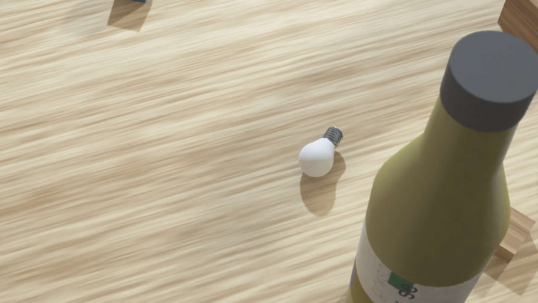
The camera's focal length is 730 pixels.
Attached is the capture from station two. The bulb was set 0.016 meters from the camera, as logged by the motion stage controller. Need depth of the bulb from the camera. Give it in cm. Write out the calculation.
0.016 meters can't be right, so I'll go by the picture.
Physical size: about 1.9 cm
Edges: (314, 141), (332, 164)
Size in the image = sqrt((332 - 314)^2 + (164 - 141)^2) = 29 px
Distance from the camera = focal length * physical size / size in the image = 730 * 1.9 / 29 = 47.8 cm
